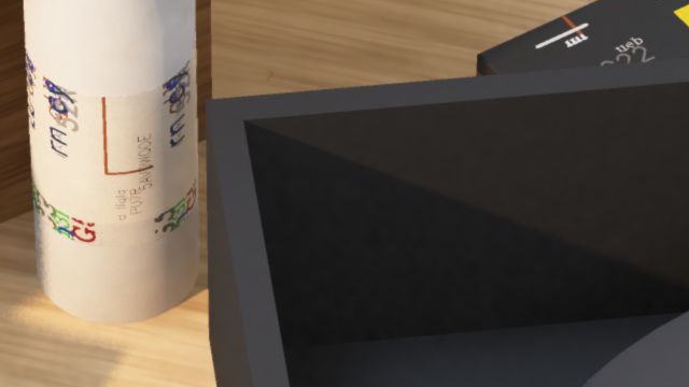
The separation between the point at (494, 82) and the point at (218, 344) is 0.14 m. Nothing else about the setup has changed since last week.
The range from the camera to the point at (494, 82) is 1.72 m.
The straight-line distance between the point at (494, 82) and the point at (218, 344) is 0.14 m.
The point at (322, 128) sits 1.71 m from the camera.
